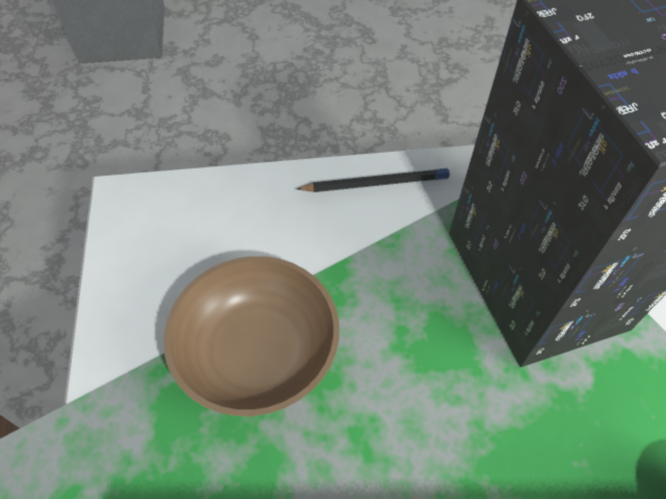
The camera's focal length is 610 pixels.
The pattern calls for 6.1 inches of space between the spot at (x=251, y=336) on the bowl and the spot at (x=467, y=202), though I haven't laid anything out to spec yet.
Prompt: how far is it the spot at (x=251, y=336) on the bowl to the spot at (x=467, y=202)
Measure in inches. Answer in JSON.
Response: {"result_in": 5.3}

